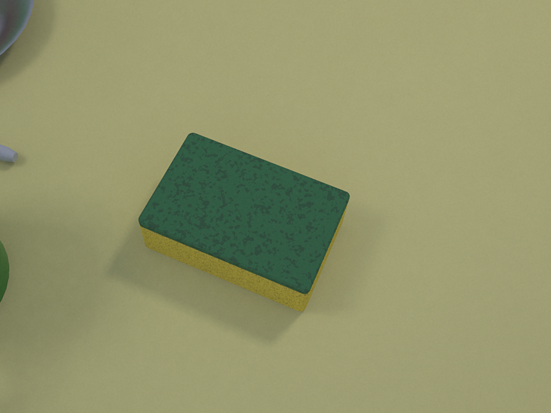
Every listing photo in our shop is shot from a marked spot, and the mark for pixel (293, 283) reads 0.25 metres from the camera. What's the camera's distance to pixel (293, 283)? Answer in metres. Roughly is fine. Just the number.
0.25
